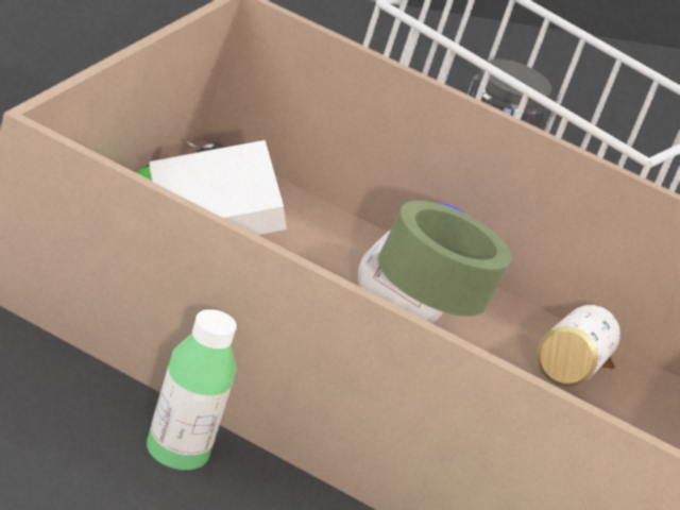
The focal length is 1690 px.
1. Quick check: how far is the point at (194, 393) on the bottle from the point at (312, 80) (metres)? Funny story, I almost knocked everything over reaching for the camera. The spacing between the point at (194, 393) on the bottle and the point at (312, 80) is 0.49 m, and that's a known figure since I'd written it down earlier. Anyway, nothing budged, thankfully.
0.49 m
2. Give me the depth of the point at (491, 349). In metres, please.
The depth is 1.57 m.
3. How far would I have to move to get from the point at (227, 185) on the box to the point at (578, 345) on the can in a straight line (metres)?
I get 0.33 m.
